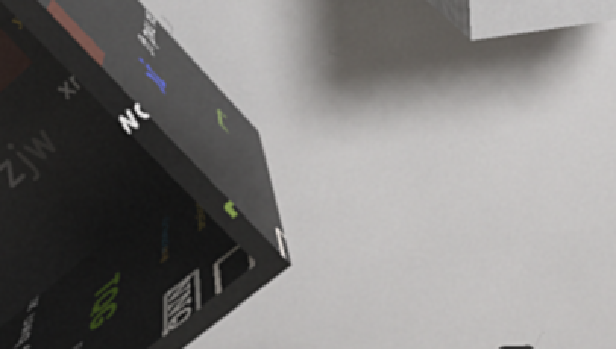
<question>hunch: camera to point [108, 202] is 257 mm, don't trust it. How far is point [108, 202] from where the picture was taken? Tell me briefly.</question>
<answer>Point [108, 202] sits 223 mm from the camera.</answer>
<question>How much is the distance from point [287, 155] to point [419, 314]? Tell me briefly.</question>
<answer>From point [287, 155] to point [419, 314] it is 56 mm.</answer>
